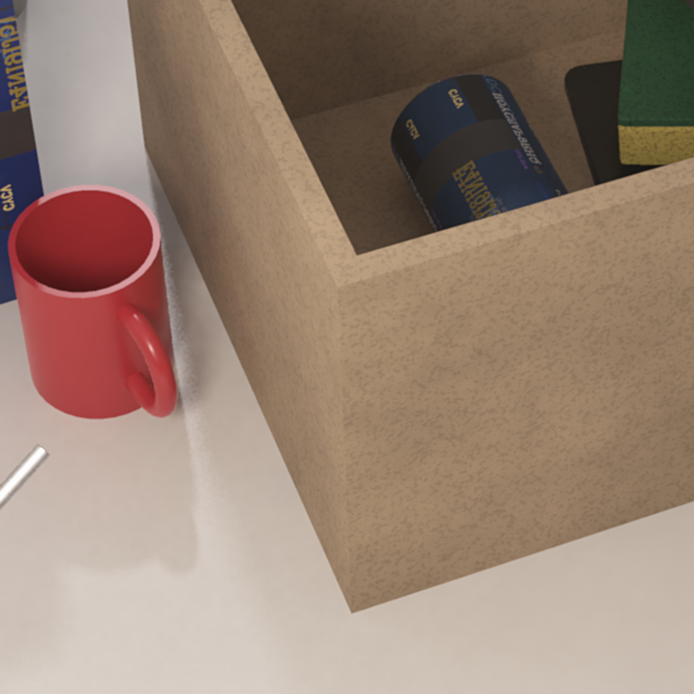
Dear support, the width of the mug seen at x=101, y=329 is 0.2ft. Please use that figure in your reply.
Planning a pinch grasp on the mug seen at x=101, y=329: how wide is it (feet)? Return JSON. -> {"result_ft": 0.2}
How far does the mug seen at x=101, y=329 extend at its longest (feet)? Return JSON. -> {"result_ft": 0.3}
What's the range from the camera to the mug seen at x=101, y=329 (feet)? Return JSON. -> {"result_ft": 3.7}
